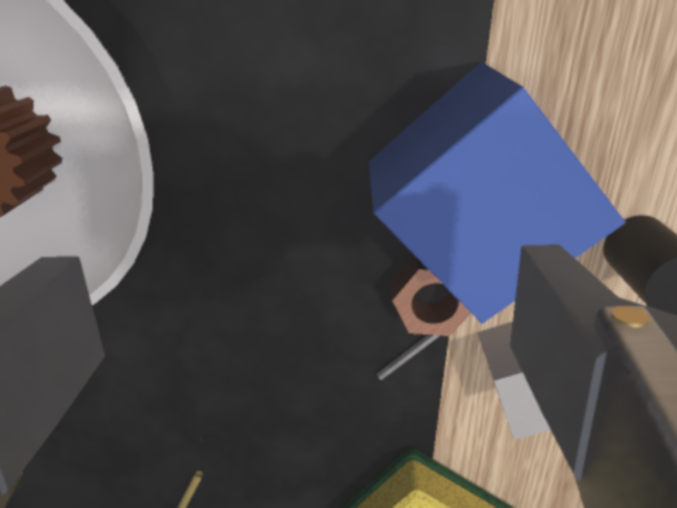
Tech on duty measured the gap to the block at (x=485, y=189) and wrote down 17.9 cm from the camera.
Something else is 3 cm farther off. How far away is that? 20.9 cm
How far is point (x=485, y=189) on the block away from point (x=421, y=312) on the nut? 9.6 cm
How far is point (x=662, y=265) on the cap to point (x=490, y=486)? 18.1 cm
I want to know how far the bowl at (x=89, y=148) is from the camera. 23.5 cm
